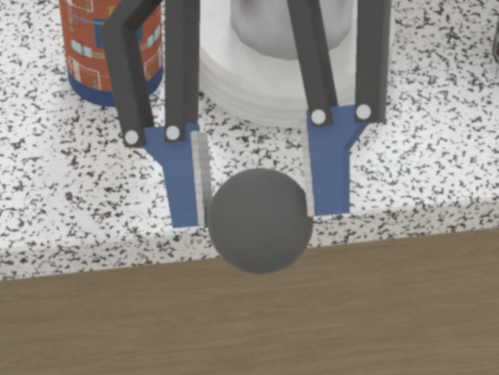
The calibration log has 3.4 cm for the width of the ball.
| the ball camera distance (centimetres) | 45.2 |
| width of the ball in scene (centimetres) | 3.4 |
